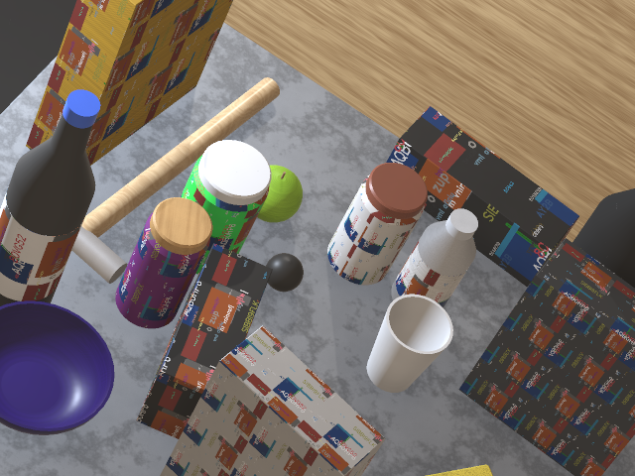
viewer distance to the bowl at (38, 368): 225 centimetres.
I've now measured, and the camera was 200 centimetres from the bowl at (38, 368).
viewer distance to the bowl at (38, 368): 200 centimetres.
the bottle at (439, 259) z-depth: 210 centimetres.
